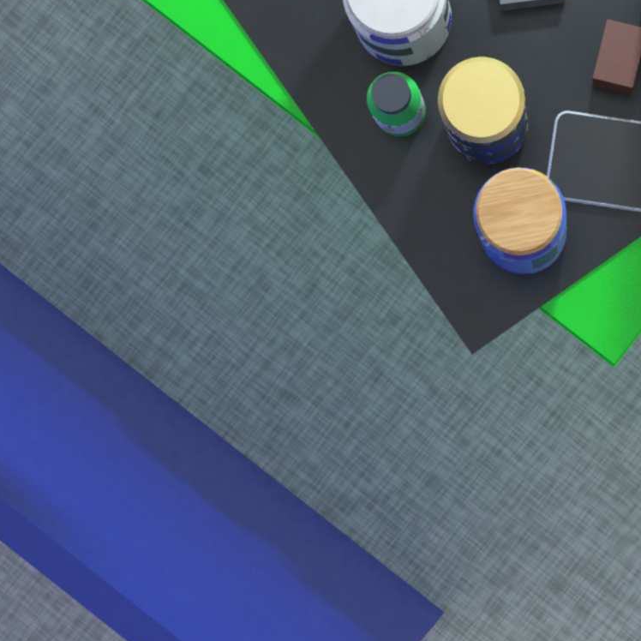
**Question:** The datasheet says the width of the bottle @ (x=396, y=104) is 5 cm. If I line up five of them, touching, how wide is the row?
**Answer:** 25 cm

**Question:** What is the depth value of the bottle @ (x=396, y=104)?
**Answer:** Around 201 cm

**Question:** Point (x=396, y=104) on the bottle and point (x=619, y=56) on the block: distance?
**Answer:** Around 23 cm

